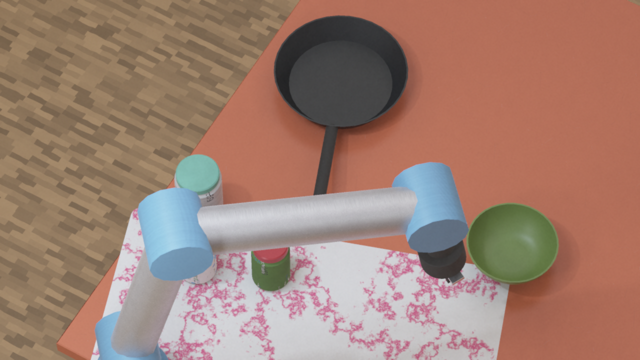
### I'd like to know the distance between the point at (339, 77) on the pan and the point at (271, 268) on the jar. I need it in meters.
0.46

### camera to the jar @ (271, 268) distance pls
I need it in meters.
3.86

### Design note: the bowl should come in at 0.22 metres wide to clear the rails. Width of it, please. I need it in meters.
0.15

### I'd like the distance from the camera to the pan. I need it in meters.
4.16

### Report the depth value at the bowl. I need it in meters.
3.98

